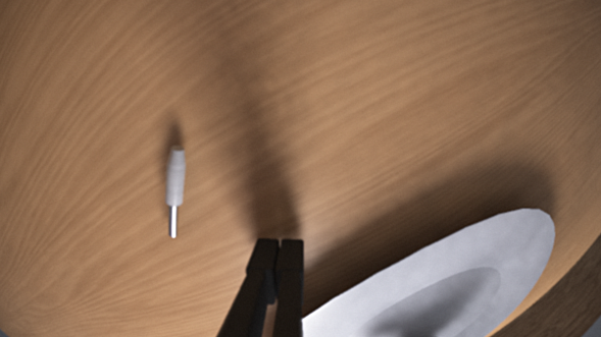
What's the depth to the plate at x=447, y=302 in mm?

152 mm

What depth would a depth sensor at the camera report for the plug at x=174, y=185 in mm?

83 mm

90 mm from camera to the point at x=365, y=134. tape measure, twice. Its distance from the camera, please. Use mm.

90 mm

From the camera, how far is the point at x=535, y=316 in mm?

376 mm

